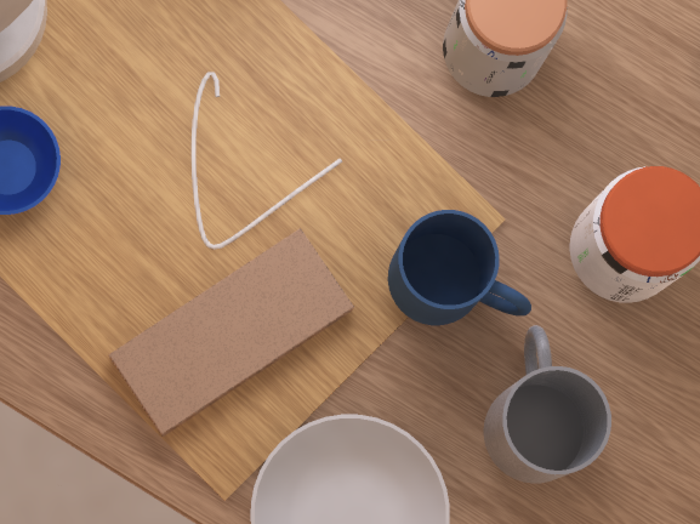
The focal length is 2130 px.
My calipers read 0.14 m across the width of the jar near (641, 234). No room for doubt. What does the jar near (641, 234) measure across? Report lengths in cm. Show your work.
Physical size: about 14.0 cm (as stated)
Answer: 14.0 cm
